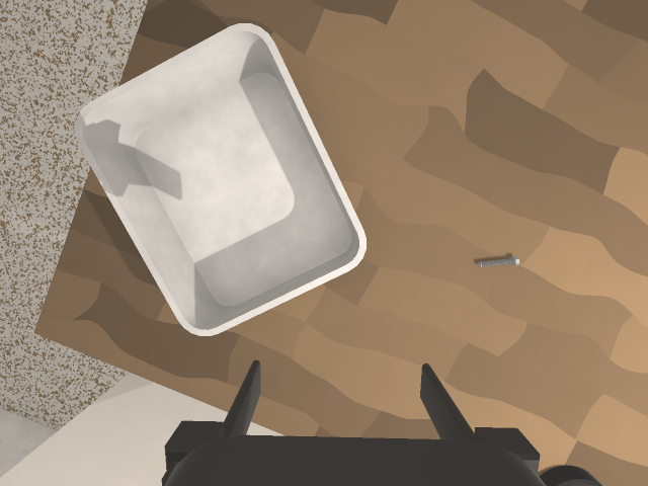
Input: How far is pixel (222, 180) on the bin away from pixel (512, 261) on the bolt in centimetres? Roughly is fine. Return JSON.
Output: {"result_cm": 34}
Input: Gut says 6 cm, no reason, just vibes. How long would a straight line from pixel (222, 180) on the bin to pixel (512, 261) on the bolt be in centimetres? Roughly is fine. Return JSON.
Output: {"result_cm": 34}
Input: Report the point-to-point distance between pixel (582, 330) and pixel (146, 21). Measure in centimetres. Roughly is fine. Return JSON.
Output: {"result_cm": 60}
